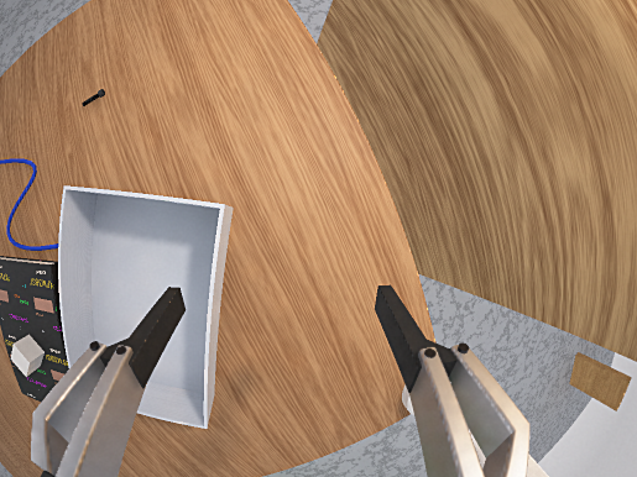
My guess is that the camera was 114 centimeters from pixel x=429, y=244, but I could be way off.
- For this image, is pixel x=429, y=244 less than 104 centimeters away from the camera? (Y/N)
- Y
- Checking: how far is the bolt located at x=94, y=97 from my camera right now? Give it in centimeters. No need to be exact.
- 19 centimeters
